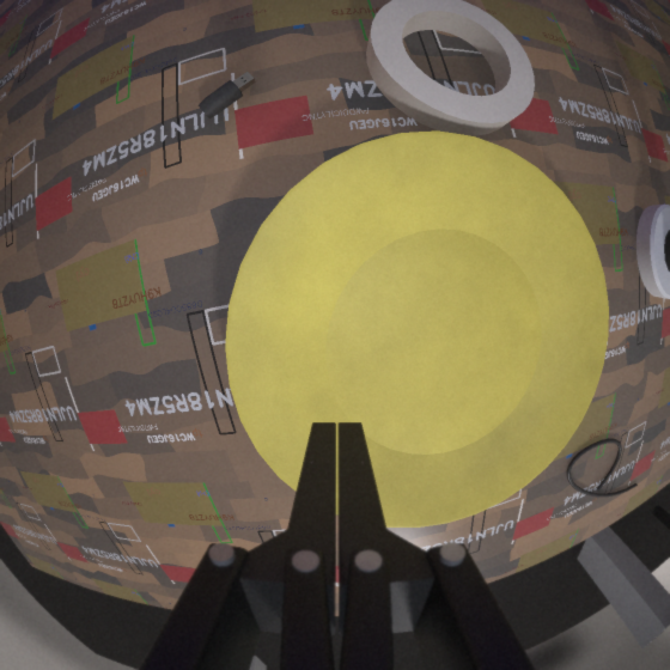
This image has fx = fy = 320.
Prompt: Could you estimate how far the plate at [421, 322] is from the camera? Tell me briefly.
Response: About 19.2 centimetres.

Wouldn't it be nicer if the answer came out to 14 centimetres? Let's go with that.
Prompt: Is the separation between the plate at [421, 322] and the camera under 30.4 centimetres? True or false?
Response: true

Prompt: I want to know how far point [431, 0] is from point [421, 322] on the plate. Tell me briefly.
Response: That's roughly 23.1 centimetres.

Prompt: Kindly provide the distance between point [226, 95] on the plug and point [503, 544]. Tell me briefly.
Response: My estimate is 44.7 centimetres.

